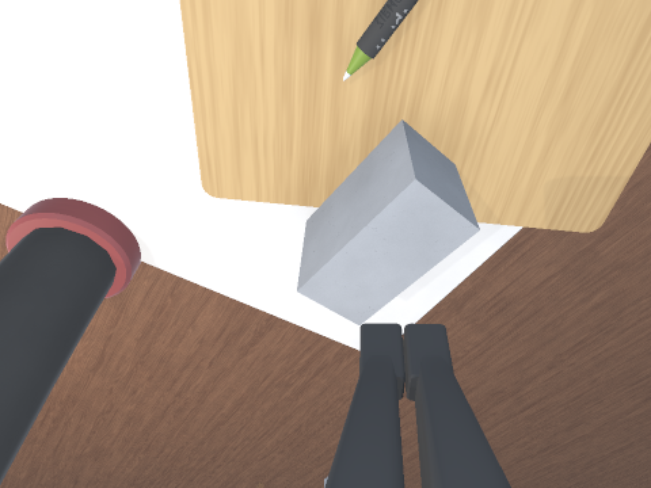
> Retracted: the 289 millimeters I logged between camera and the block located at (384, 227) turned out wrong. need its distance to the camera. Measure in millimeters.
250
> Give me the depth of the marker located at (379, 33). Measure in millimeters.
245
